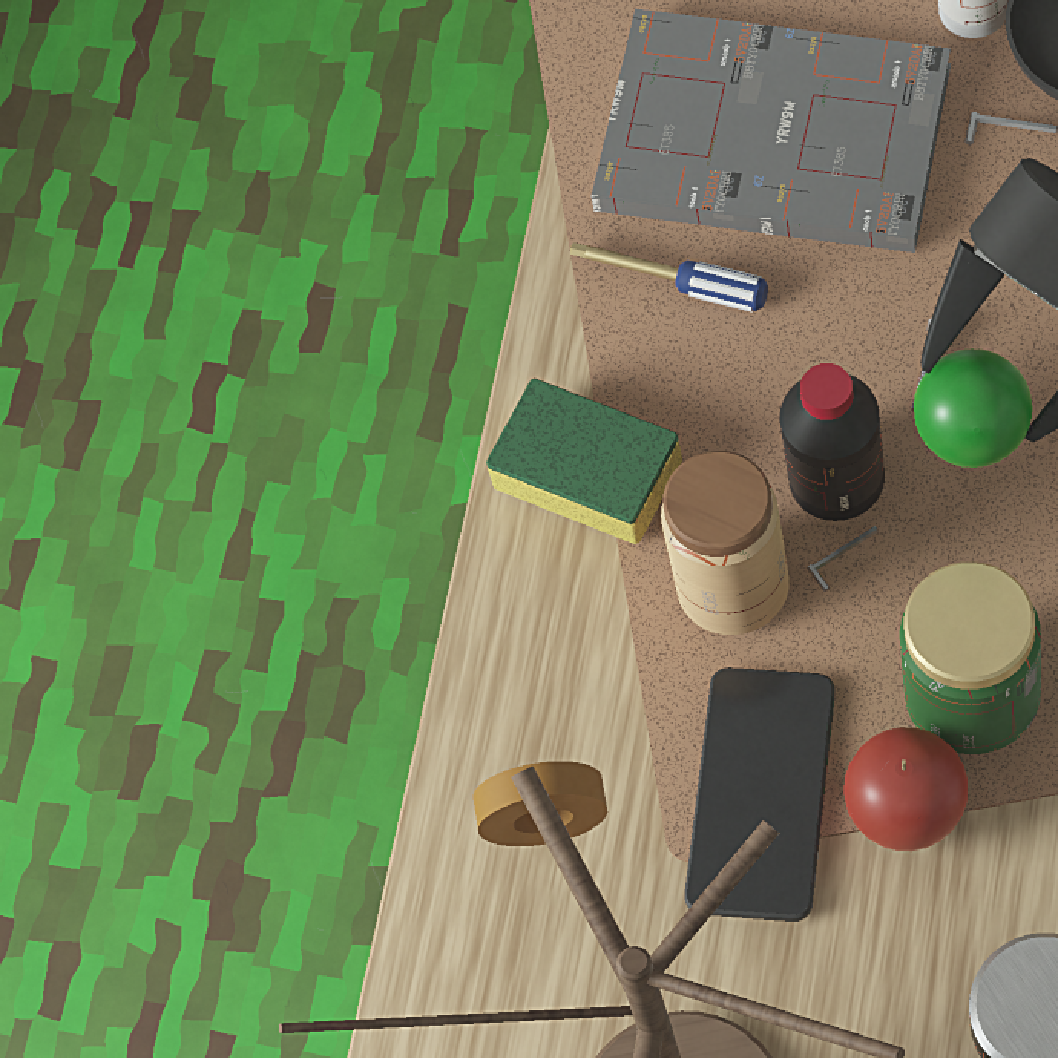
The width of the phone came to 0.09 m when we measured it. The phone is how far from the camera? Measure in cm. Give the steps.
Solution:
Physical size: about 9.0 cm (given)
Opposite edges: (699, 787), (822, 800)
Size in the image = sqrt((822 - 699)^2 + (800 - 787)^2) = 124 px
Focal length: about 3690 px
Distance = focal length * physical size / size in the image = 3690 * 9.0 / 124 = 267.8 cm
